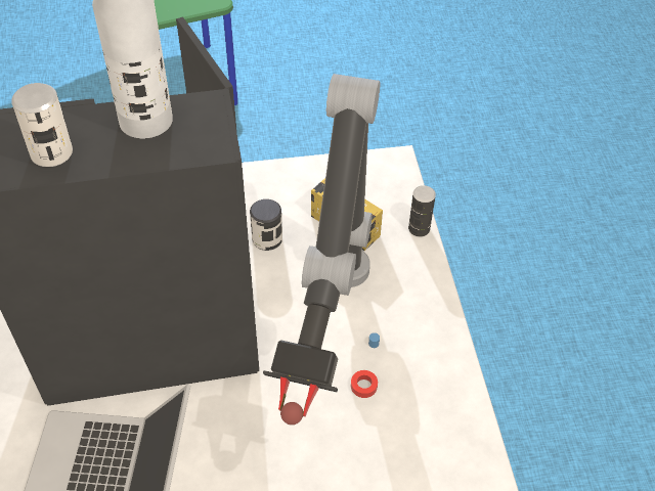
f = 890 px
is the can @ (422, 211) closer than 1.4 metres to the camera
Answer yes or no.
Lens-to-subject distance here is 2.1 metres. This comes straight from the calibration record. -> No.
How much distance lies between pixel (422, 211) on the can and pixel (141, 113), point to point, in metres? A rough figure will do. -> 0.9
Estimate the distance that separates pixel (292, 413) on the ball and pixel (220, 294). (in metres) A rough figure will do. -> 0.3
